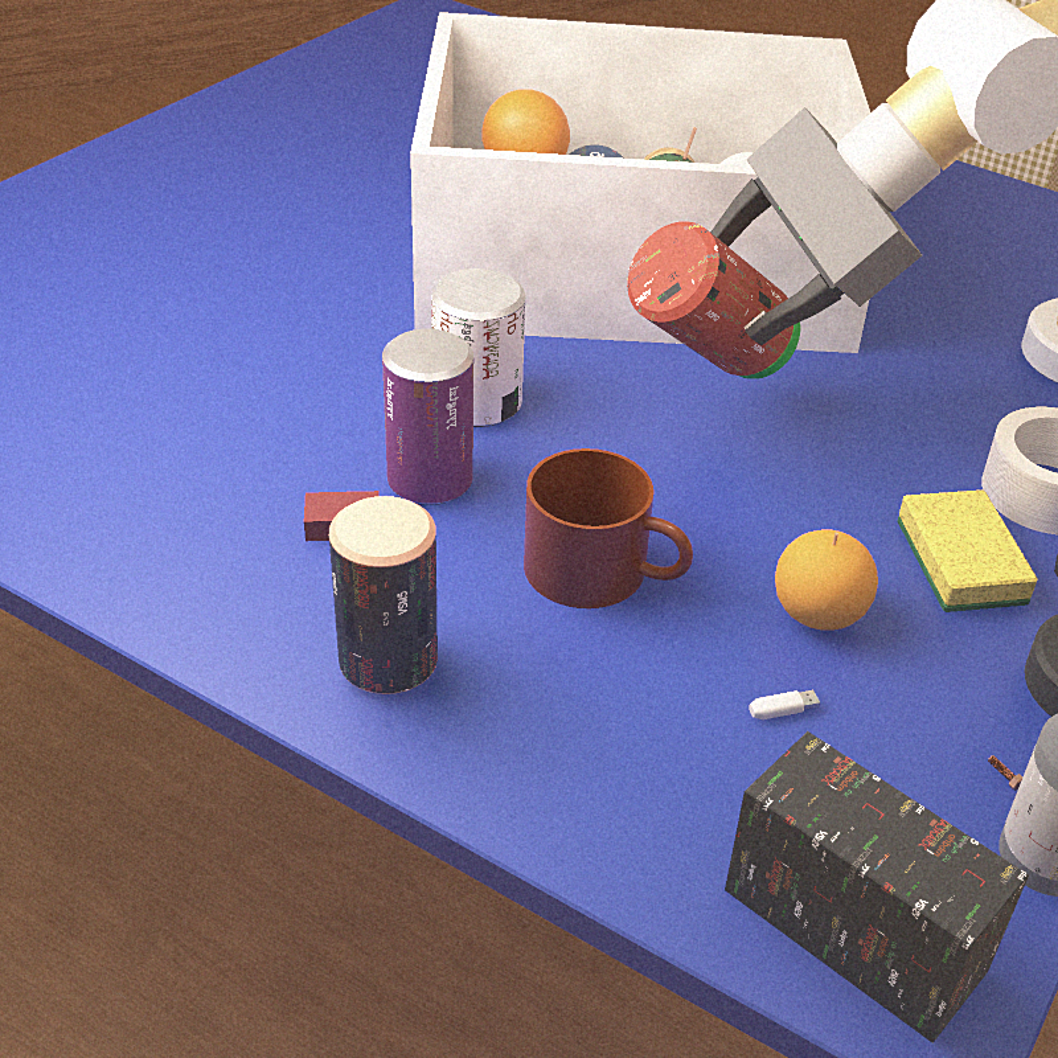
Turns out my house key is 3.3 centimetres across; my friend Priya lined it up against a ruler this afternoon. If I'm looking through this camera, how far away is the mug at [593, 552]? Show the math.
Physical size ≈ 10.7 cm
Opposite edges: (525, 528), (679, 528)
Size in pixels = 679 − 525 = 154 px
Focal length ≈ 1450 px
Distance = focal length × physical size / size in pixels = 1450 × 10.7 / 154 = 100.7 cm
